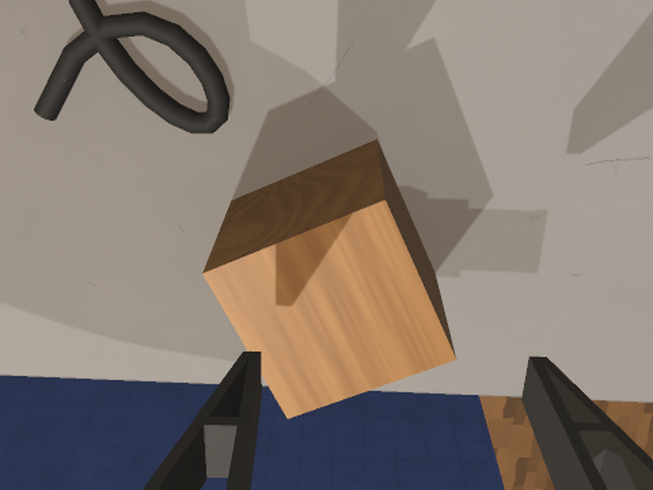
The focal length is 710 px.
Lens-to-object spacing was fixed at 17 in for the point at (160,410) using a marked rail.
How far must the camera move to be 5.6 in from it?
11.4 in.

